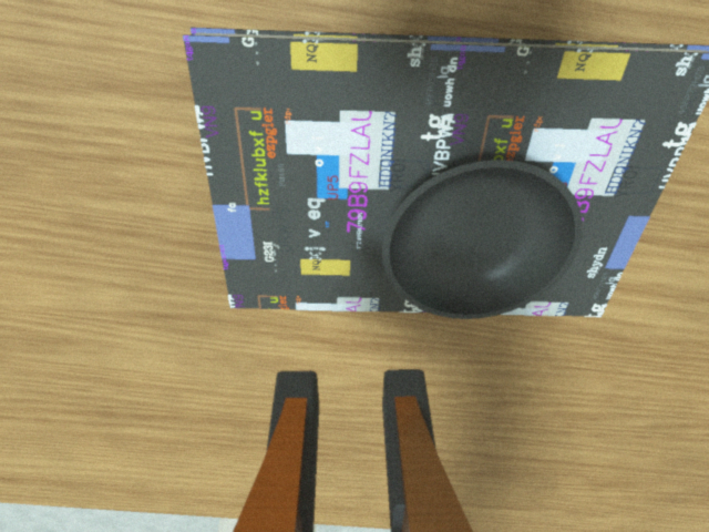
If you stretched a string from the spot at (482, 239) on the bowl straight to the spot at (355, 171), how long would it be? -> 65 mm
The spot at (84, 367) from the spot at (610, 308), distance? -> 306 mm
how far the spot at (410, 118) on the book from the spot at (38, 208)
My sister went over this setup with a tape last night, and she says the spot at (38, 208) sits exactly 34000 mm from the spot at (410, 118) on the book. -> 34000 mm can't be right. It looks like about 174 mm.
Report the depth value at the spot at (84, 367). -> 298 mm
